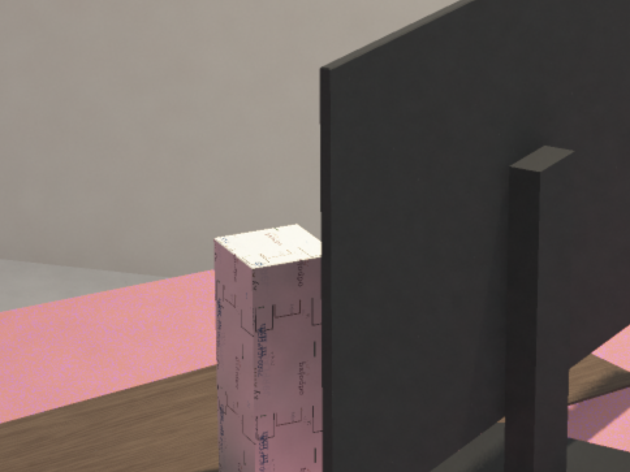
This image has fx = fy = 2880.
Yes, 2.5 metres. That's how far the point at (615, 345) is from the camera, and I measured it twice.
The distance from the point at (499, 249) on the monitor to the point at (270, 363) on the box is 0.2 metres.
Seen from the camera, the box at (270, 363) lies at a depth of 2.16 metres.
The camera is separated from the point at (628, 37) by 2.22 metres.
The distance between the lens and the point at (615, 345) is 2.5 metres.
